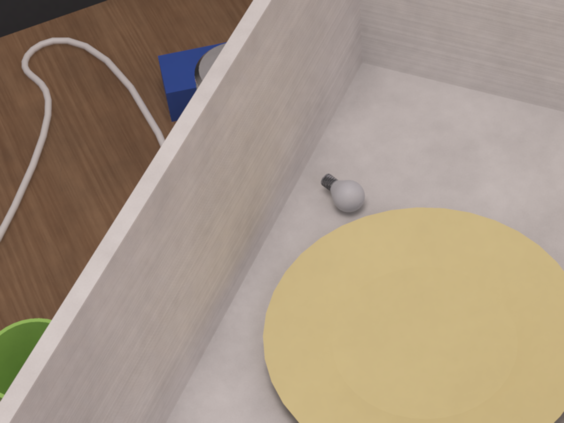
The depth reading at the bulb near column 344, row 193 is 123.3 cm.
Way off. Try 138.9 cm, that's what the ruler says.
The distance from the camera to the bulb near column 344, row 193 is 138.9 cm.
